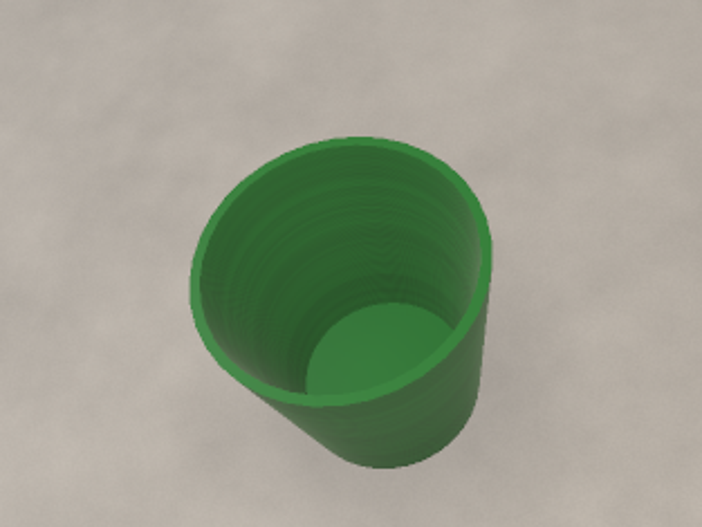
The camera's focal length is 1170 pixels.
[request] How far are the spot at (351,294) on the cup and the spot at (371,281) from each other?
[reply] 0.008 metres
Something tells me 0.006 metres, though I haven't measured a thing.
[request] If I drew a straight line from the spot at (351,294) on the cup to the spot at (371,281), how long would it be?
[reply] 0.008 metres
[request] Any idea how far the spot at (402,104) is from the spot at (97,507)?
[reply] 0.178 metres
